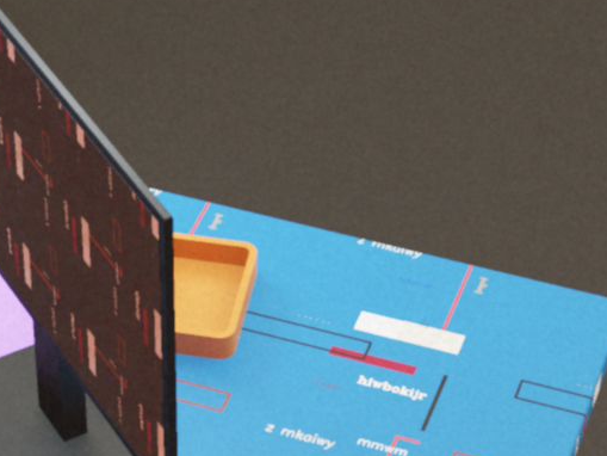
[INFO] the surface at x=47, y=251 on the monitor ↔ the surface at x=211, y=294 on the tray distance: 38 centimetres
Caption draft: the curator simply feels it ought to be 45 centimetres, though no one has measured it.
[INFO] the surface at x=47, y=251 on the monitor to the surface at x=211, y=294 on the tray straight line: 38 centimetres
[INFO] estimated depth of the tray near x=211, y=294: 249 centimetres
